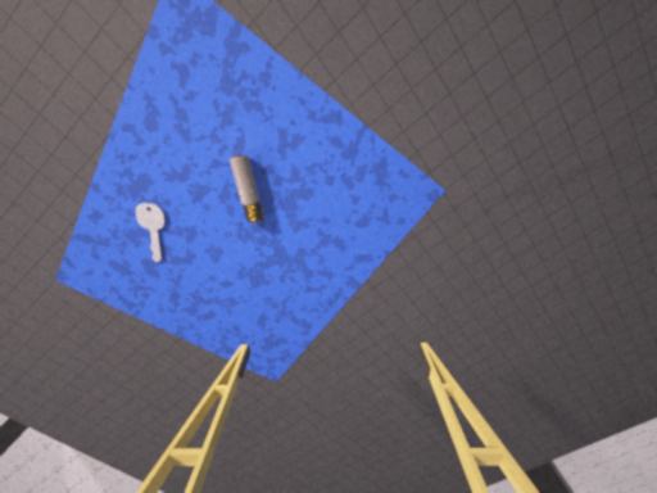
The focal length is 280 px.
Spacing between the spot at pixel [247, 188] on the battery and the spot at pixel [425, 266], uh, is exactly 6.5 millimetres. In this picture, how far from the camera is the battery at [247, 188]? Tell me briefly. It's about 208 millimetres away.
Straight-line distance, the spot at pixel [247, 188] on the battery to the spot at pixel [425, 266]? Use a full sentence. Roughly 171 millimetres. The 6.5 millimetres figure must have the wrong number or unit.
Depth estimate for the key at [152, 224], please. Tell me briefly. About 230 millimetres.
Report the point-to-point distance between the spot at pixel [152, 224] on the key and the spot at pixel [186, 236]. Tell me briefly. Looks like 28 millimetres.
